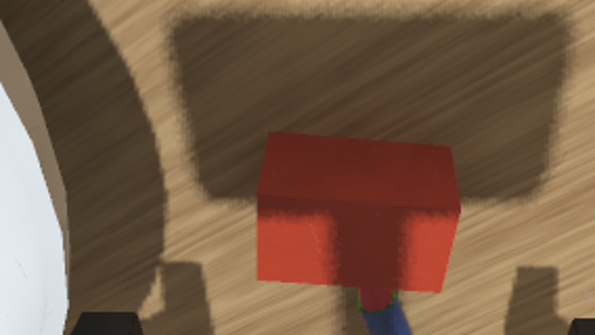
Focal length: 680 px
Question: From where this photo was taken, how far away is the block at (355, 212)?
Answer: 0.123 m from the camera.

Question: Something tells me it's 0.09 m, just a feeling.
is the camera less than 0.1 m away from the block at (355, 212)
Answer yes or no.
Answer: No

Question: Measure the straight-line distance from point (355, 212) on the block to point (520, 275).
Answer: roughly 0.057 m

